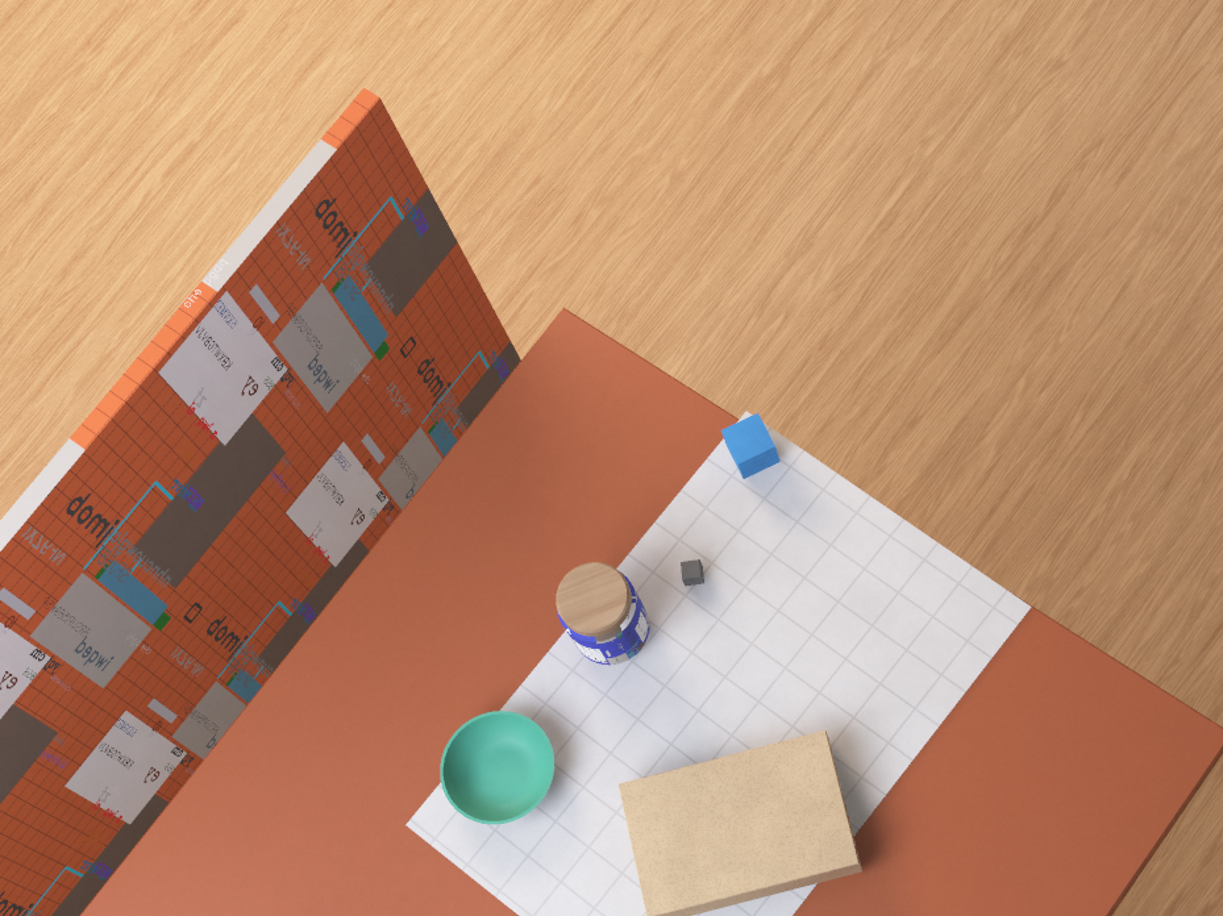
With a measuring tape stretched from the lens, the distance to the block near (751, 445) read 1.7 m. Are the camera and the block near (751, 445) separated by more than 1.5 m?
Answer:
Yes.
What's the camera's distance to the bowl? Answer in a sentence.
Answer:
The range from the camera to the bowl is 1.7 m.
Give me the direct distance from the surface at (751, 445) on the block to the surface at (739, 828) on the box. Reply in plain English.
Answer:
Straight-line distance, the surface at (751, 445) on the block to the surface at (739, 828) on the box: 0.3 m.
